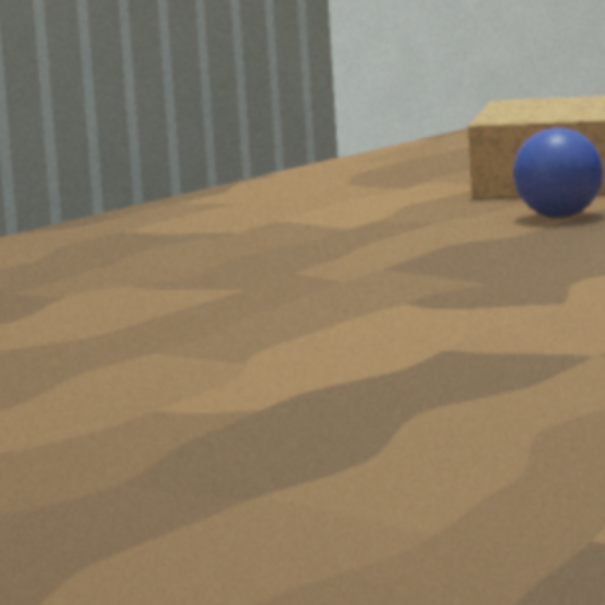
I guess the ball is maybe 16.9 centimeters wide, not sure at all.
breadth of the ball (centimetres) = 3.8
